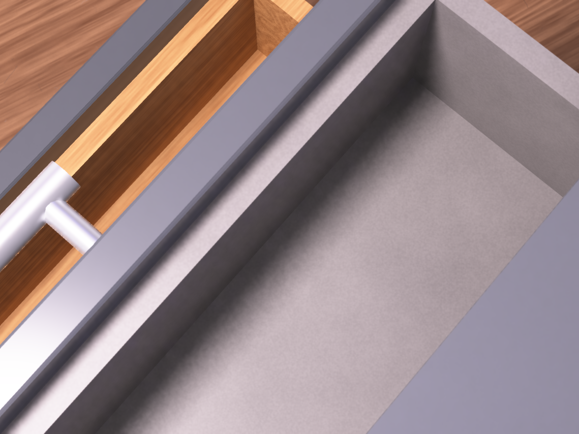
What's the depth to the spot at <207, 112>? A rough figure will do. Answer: 44cm
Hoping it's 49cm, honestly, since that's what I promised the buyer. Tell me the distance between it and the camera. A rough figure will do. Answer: 44cm
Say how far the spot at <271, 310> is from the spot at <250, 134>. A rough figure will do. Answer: 8cm
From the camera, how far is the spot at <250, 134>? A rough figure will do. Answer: 27cm
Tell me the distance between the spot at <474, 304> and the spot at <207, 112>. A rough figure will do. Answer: 22cm
